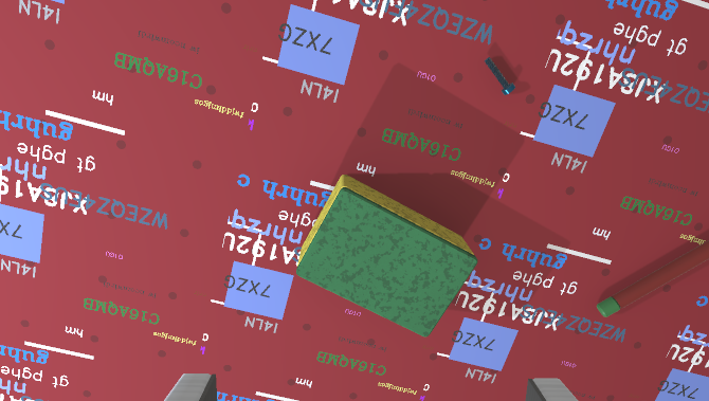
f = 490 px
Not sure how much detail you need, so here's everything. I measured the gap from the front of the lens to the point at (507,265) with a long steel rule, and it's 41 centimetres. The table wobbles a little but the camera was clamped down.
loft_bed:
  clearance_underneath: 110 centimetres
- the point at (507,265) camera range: 41 centimetres.
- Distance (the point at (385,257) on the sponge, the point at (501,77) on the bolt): 15.8 centimetres.
